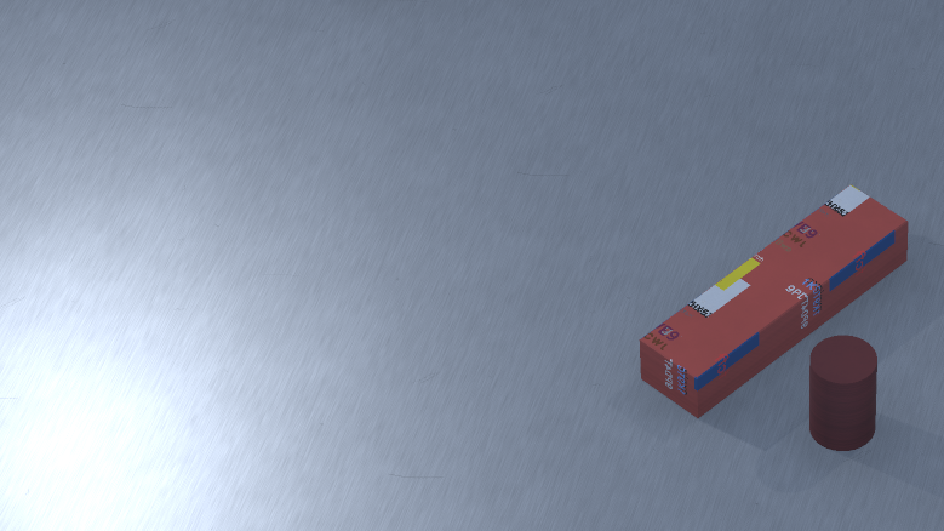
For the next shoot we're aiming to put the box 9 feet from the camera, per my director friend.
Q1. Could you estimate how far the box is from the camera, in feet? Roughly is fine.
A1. 7 feet

